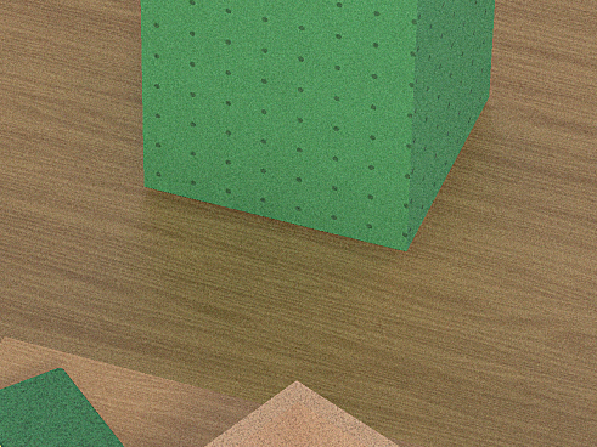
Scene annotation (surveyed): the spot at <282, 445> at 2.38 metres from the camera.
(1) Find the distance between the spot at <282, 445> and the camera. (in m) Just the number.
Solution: 2.38
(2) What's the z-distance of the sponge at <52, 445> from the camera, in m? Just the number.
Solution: 2.47
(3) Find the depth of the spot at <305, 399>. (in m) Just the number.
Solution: 2.37
